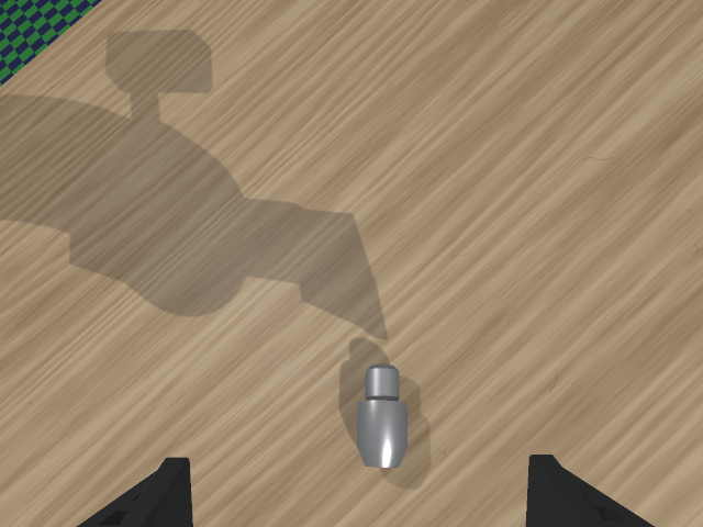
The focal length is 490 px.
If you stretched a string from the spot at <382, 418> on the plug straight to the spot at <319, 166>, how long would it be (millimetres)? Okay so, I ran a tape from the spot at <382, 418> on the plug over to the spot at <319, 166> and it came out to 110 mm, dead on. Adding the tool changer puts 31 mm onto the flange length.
110
